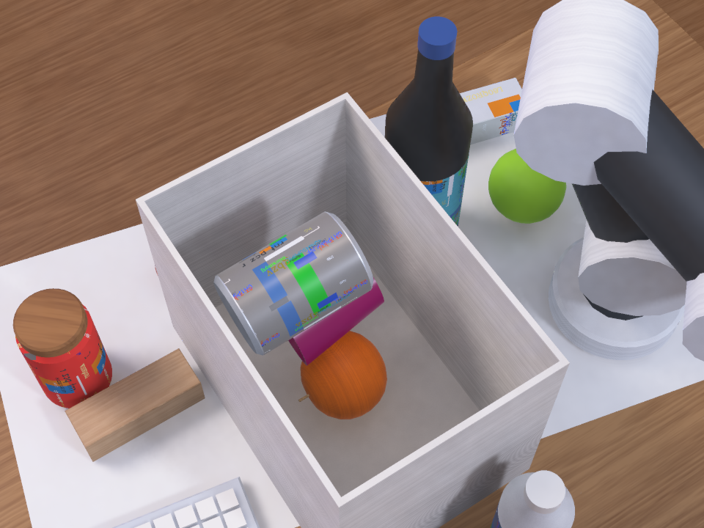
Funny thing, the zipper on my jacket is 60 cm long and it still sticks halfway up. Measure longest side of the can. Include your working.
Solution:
Distance from the camera ≈ 88.3 cm
Opposite edges: (232, 319), (357, 244)
Apparent size = √((357 - 232)² + (319 - 244)²) = 146 px
Focal length ≈ 1130 px
Actual size = distance from the camera · apparent size / focal length = 88.3 · 146 / 1130 = 11.4 cm
